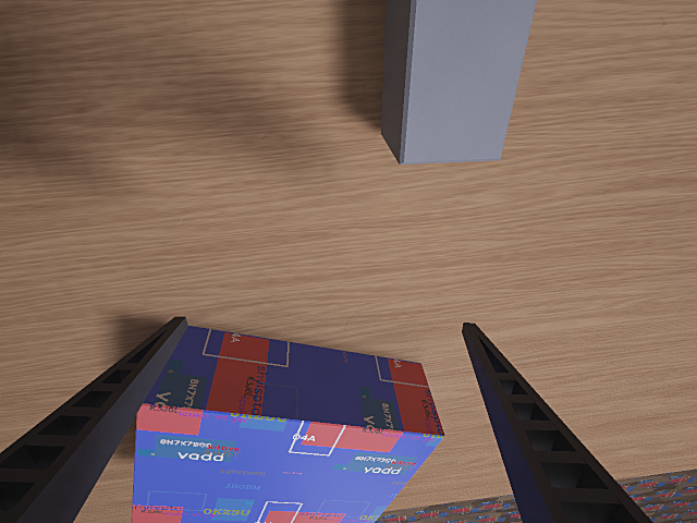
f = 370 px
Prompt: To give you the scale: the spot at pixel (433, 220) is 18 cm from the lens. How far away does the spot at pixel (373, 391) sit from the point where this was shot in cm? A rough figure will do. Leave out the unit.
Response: 21

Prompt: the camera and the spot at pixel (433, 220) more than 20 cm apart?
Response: Nope.

